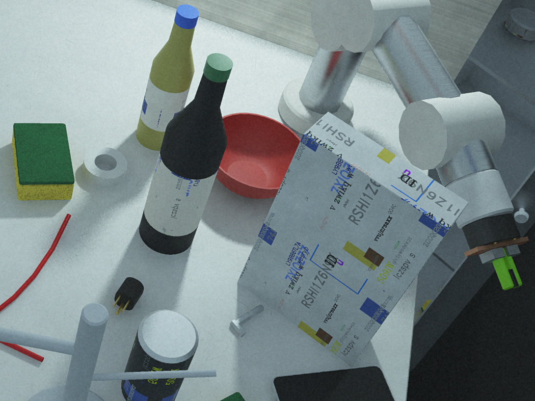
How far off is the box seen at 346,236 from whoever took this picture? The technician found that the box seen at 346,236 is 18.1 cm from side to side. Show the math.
True span ≈ 18.1 cm (given)
Endpoints: (278, 190), (410, 284)
Span in pixels = √((410 − 278)² + (284 − 190)²) = 162 px
Focal length ≈ 820 px
Distance = focal length × true span ÷ span in pixels = 820 × 18.1 ÷ 162 = 91.6 cm
